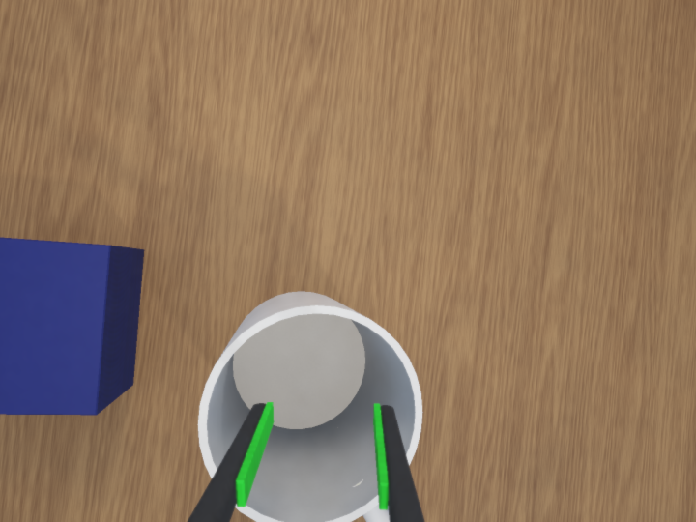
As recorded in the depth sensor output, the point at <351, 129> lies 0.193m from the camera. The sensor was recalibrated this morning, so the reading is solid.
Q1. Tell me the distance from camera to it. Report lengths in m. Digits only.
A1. 0.193

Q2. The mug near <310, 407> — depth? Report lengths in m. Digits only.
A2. 0.185

